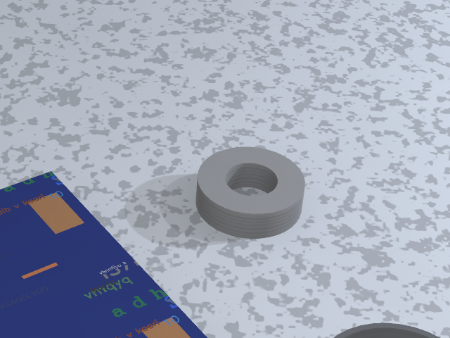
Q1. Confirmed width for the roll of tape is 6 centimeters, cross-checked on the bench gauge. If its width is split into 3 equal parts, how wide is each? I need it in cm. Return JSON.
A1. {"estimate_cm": 2}

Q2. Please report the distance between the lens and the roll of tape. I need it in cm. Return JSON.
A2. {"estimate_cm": 68.7}

